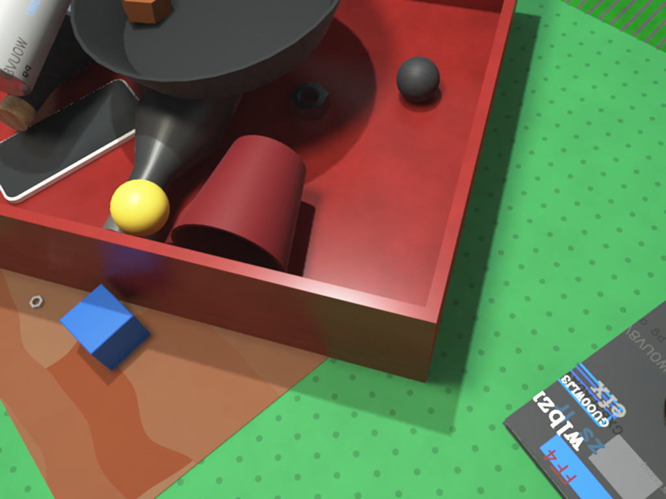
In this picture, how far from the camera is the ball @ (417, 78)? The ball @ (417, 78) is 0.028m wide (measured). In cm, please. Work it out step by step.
Actual size ≈ 2.8 cm (from the question)
Opposite edges: (396, 78), (439, 78)
Size in pixels = 439 − 396 = 43 px
Focal length ≈ 630 px
Depth = focal length × actual size ÷ size in pixels = 630 × 2.8 ÷ 43 = 41.0 cm
